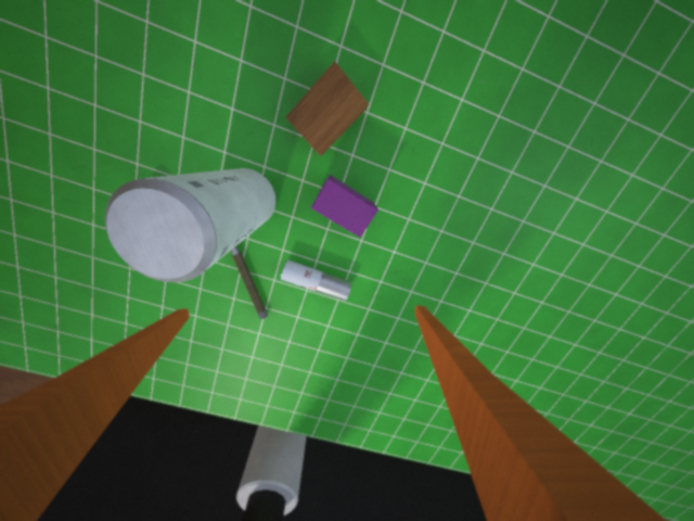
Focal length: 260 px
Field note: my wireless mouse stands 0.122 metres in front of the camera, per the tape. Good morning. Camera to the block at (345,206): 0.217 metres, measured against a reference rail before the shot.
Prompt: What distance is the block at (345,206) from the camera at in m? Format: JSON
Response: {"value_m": 0.217}

